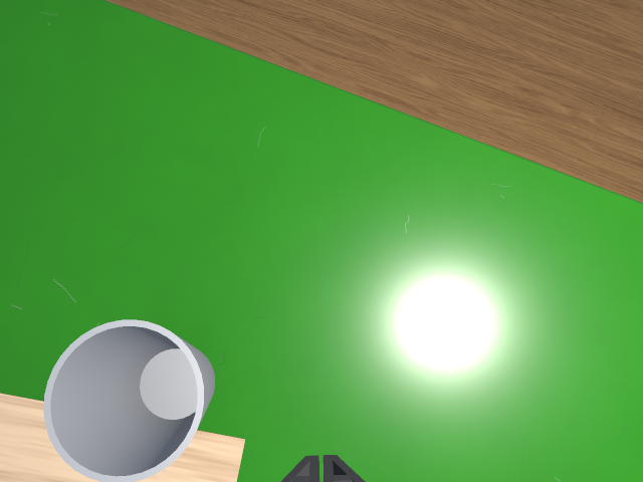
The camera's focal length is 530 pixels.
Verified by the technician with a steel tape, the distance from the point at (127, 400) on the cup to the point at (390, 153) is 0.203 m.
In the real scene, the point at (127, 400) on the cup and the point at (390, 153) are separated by 0.203 m, point to point.
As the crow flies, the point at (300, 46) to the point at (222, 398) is 0.75 m.
